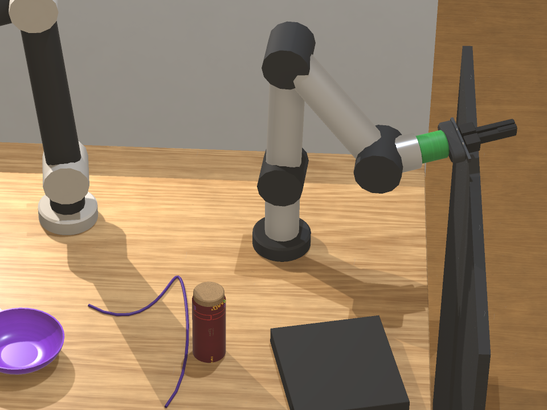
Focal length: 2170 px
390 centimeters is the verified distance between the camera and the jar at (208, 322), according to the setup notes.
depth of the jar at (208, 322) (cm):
390
